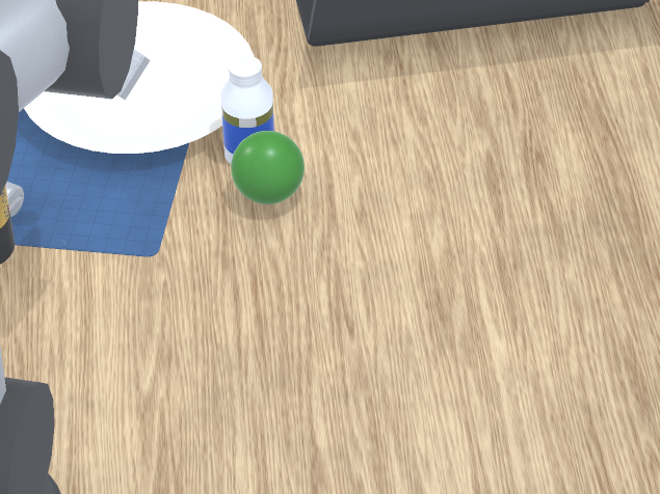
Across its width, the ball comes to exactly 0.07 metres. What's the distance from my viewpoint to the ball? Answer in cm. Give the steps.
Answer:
Actual span ≈ 7.0 cm (given)
Edge pixels: (231, 167), (304, 167)
Apparent span = 304 - 231 = 73 px
Focal length ≈ 2010 px
Depth = focal length · actual span / apparent span = 2010 · 7.0 / 73 = 192.7 cm
